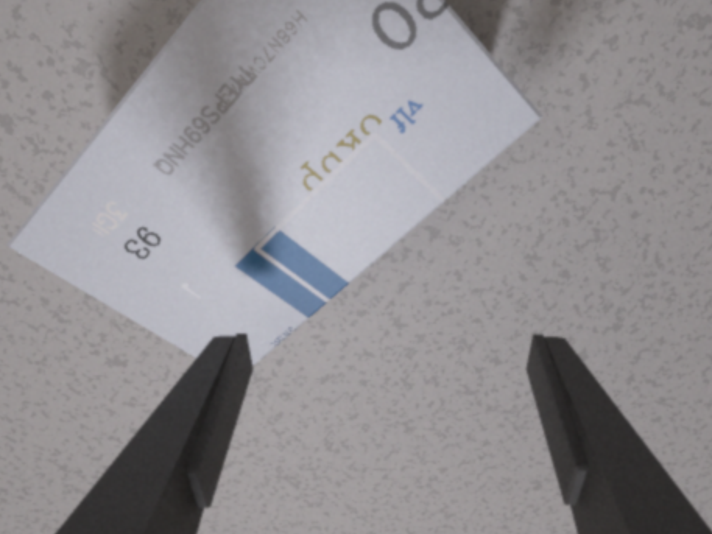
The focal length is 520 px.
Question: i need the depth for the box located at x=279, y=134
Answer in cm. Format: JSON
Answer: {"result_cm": 10.8}

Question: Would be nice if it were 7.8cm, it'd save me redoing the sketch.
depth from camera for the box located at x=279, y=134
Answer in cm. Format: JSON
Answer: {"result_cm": 10.8}

